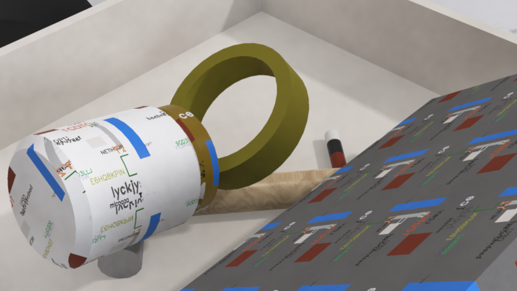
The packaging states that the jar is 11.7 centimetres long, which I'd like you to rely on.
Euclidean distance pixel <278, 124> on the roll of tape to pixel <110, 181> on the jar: 11.2 centimetres
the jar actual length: 11.7 centimetres
